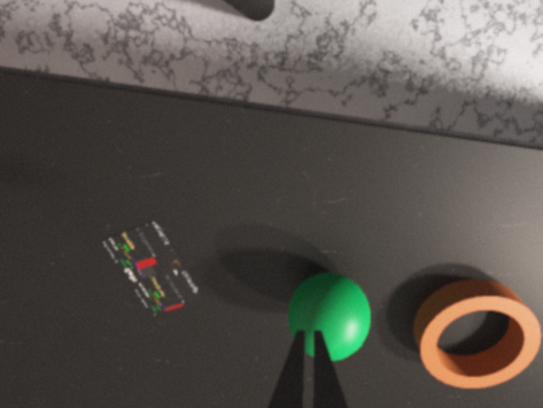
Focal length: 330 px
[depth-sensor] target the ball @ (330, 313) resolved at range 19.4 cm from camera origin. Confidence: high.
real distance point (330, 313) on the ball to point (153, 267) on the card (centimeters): 13.6
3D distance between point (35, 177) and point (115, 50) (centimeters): 59.3
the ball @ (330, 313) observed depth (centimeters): 19.4
